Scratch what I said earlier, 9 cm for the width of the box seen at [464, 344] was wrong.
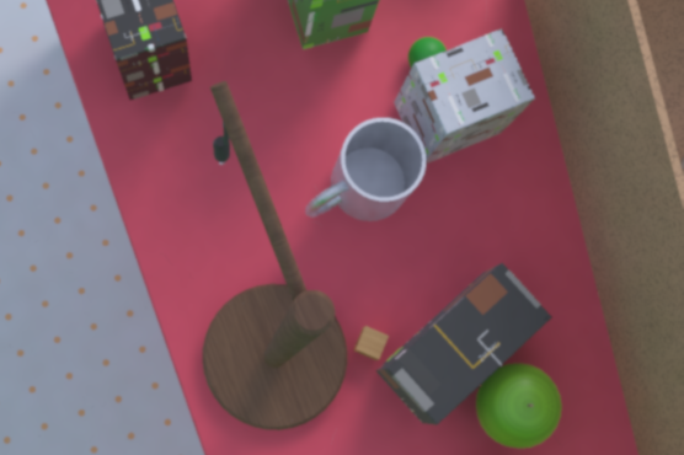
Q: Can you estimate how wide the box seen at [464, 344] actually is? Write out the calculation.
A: Distance ≈ 92.2 cm
Edge pixels: (436, 314), (491, 374)
Apparent size = √((491 - 436)² + (374 - 314)²) = 81 px
Focal length ≈ 1100 px
Real size = distance × apparent size / focal length = 92.2 × 81 / 1100 = 6.8 cm
